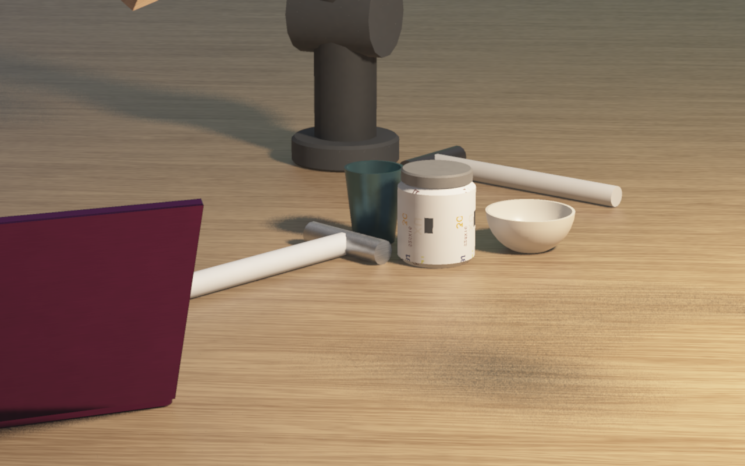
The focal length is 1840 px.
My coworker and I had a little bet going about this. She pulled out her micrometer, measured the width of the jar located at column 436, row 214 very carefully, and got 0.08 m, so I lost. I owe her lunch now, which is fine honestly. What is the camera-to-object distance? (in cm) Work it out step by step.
Physical size: about 8.0 cm (your figure)
Edges: (397, 214), (475, 214)
Size in the image = 475 - 397 = 78 px
Distance = focal length * physical size / size in the image = 1840 * 8.0 / 78 = 188.7 cm
